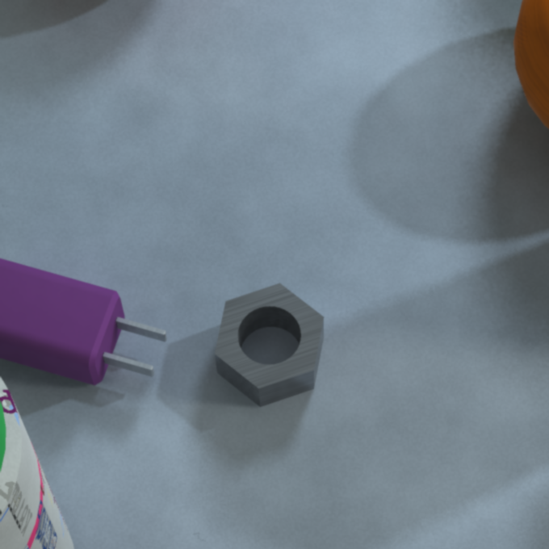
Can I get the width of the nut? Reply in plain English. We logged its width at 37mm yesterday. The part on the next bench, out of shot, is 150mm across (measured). 37mm wide.
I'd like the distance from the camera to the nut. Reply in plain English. 693mm.
